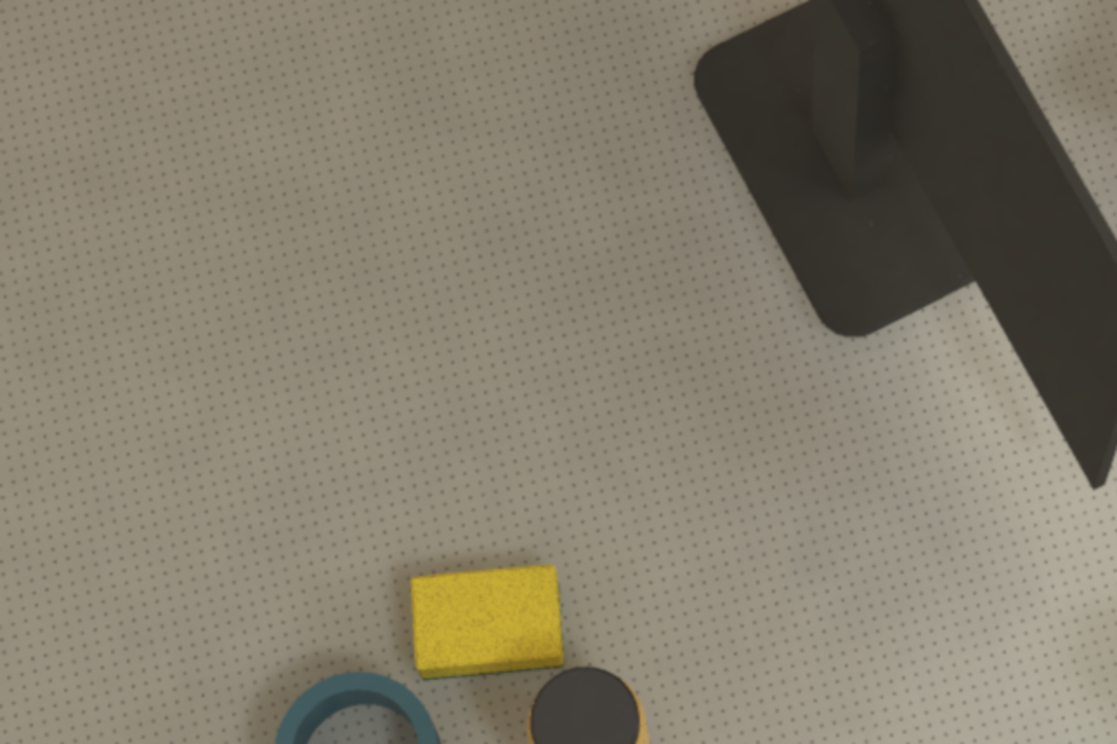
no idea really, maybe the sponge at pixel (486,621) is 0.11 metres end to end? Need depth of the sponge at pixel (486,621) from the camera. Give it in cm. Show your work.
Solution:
Actual size ≈ 9.0 cm
Edges: (413, 629), (560, 615)
Size in the image = √((560 − 413)² + (629 − 615)²) = 148 px
Focal length ≈ 3630 px
Distance from the camera = focal length × actual size ÷ size in the image = 3630 × 9.0 ÷ 148 = 220.7 cm
